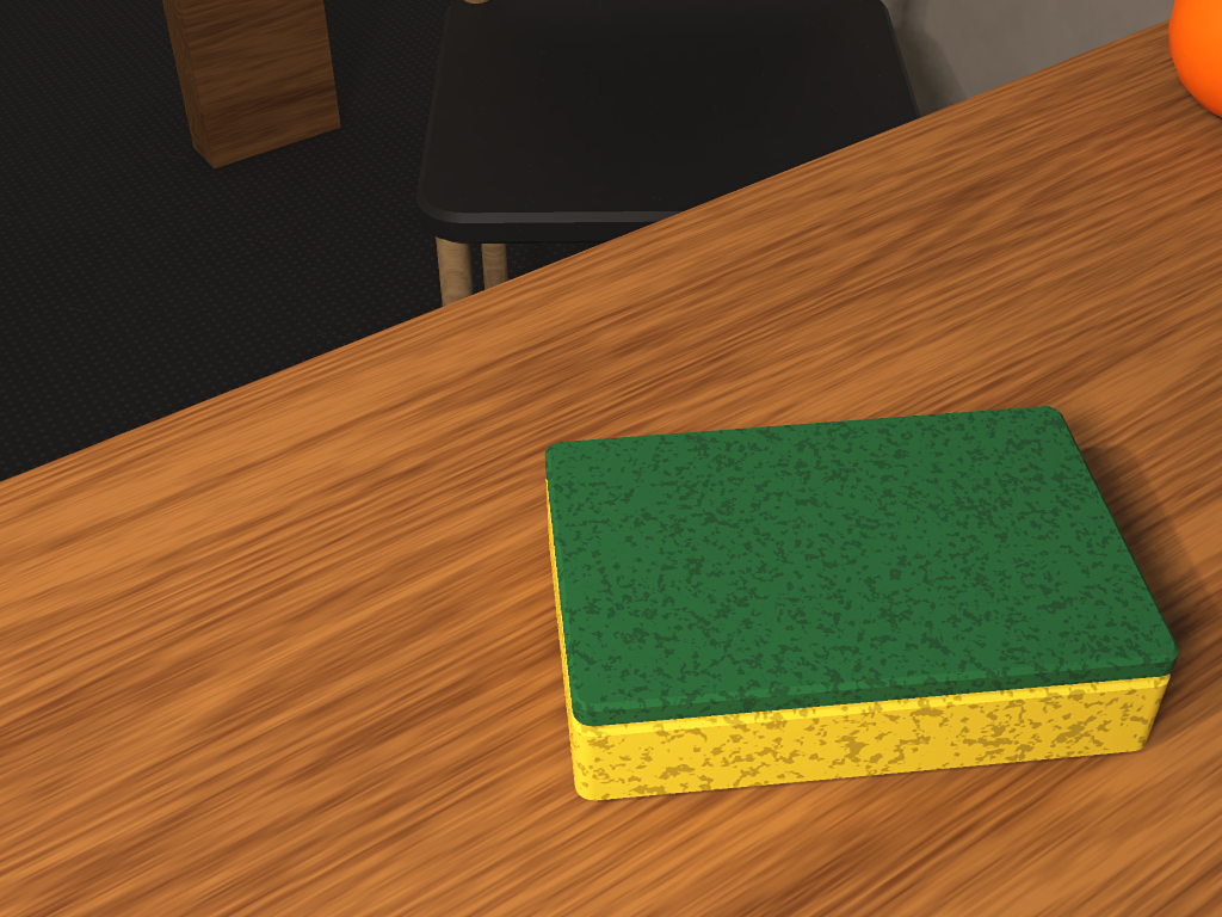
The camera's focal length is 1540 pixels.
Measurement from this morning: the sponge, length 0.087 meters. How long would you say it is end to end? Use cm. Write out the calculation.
Actual size ≈ 8.7 cm (given)
So the length is 8.7 cm.
